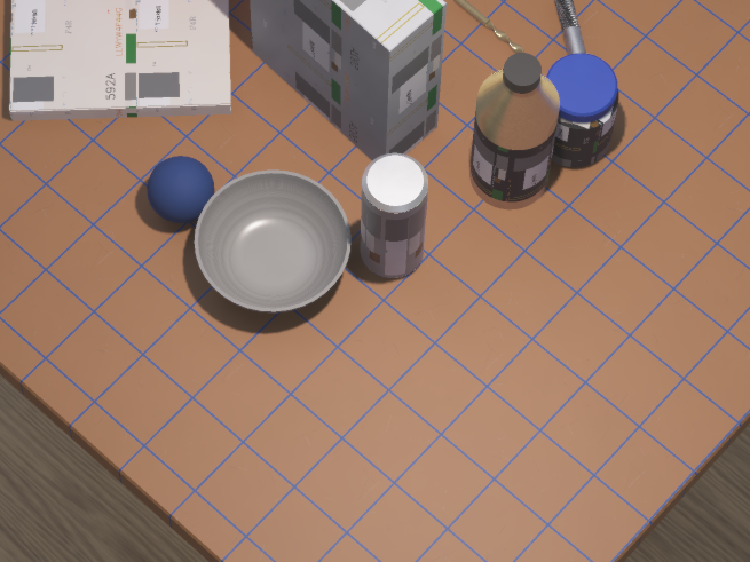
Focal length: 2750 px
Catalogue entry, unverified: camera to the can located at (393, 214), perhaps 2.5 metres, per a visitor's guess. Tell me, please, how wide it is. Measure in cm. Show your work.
Distance from the camera ~ 219.6 cm
Endpoints: (360, 214), (424, 217)
Apparent span = sqrt((424 - 360)**2 + (217 - 214)**2) = 64 px
True span = distance from the camera * apparent span / focal length = 219.6 * 64 / 2750 = 5.1 cm
